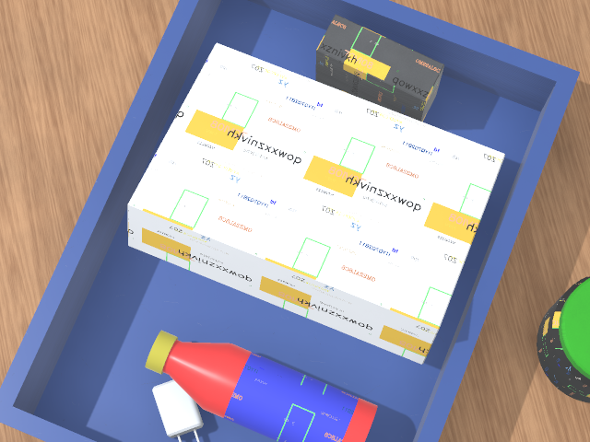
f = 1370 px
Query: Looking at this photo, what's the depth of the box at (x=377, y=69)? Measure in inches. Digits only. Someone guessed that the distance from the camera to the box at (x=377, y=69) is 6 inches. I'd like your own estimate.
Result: 40.3
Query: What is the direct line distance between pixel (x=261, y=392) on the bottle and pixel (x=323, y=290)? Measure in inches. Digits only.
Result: 3.5
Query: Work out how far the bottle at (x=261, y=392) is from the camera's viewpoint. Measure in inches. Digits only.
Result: 38.6
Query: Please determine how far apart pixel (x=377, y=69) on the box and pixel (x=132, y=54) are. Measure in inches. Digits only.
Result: 8.4
